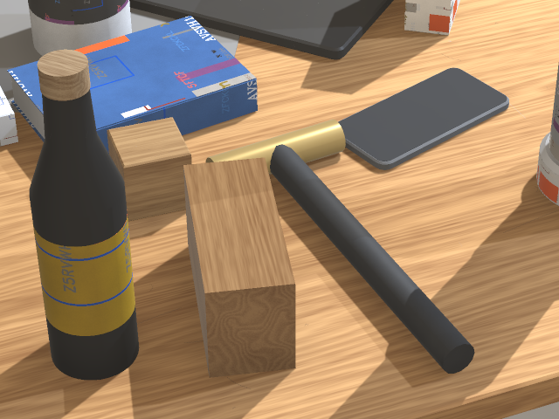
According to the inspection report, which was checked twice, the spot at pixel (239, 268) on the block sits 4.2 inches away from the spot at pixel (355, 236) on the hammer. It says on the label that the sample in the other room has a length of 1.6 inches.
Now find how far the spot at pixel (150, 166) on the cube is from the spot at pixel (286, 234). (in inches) It comes to 3.6 inches.
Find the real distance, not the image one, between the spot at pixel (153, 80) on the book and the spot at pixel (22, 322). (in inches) Straight line: 8.6 inches.
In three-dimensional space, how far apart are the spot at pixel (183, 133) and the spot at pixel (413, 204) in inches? It comes to 6.4 inches.
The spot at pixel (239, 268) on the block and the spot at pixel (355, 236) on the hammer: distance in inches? Straight line: 4.2 inches.
